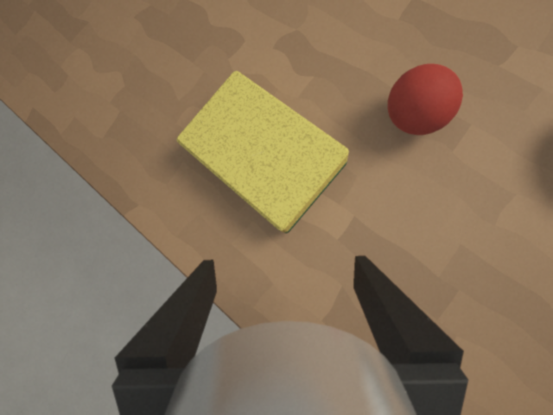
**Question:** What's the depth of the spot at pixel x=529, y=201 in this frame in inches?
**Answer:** ~7.1in

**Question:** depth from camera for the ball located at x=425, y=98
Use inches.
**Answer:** ~6.4in

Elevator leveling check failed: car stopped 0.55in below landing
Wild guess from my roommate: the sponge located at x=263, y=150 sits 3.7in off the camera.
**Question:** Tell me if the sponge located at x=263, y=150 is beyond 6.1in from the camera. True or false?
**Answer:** True

